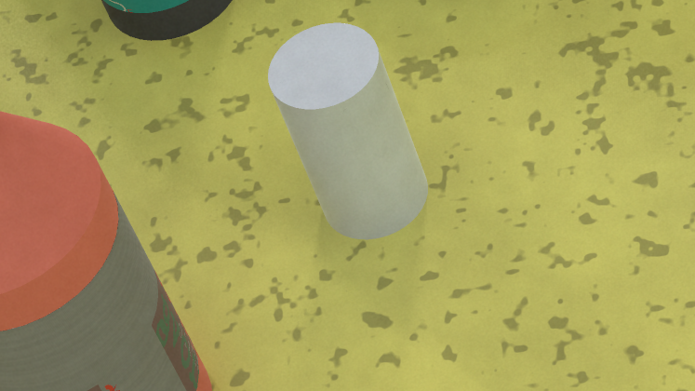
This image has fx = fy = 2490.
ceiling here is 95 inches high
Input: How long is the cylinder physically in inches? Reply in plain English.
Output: The longest visible dimension of the cylinder is 2.9 inches.
